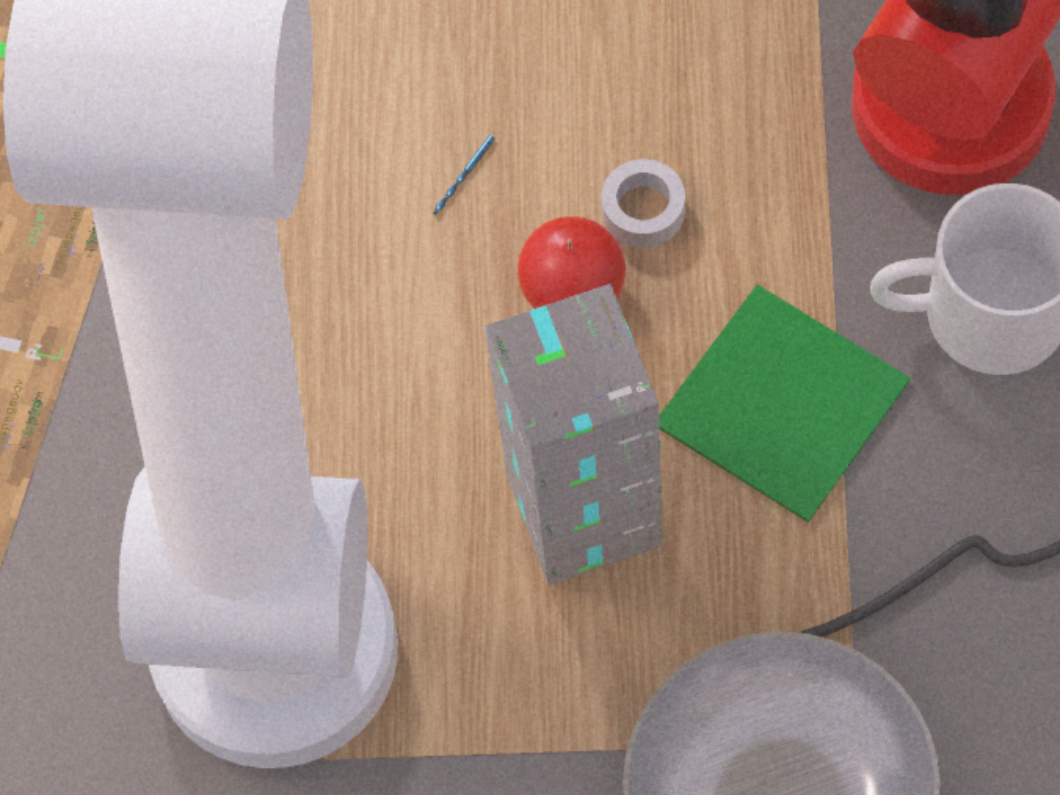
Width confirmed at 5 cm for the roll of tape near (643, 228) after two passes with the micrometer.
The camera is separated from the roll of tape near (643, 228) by 193 cm.
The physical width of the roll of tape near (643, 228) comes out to 5 cm.
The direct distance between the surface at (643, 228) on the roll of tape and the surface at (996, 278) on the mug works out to 22 cm.
